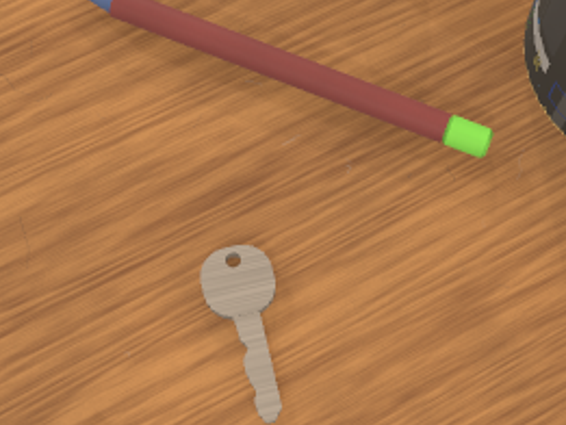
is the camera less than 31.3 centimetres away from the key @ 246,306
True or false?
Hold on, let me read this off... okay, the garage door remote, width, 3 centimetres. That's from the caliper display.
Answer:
true
